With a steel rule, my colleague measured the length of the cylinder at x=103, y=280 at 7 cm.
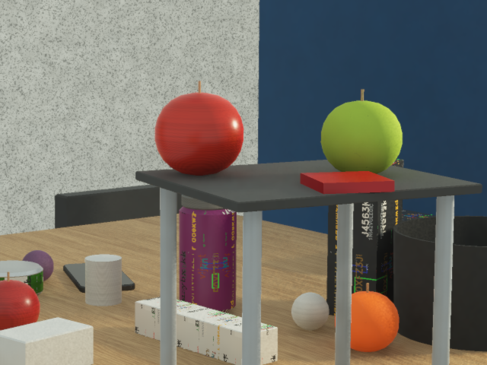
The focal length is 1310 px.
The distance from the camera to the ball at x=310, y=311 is 163 cm.
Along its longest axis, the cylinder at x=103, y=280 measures 7 cm.
